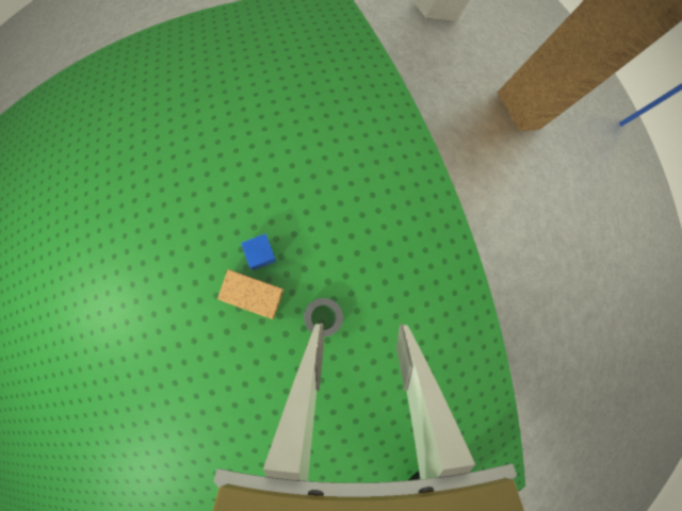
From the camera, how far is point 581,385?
Approximately 130.8 centimeters
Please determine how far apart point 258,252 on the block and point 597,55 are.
Approximately 166.4 centimeters
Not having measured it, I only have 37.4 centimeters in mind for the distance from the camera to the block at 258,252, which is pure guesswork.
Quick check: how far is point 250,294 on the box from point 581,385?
Approximately 204.4 centimeters
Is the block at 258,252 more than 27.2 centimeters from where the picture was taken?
Yep
